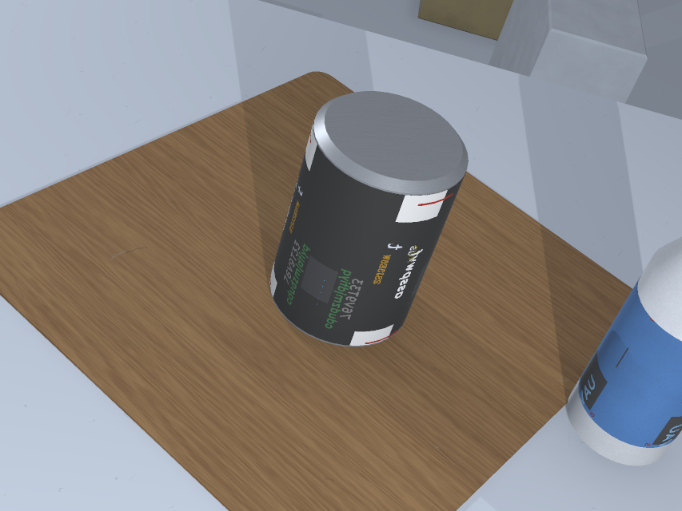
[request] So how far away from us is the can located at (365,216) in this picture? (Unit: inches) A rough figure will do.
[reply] 19
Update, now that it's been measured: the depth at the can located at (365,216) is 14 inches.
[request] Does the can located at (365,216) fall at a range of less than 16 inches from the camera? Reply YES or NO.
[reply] YES.
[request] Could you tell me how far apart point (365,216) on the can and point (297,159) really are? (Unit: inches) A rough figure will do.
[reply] 5
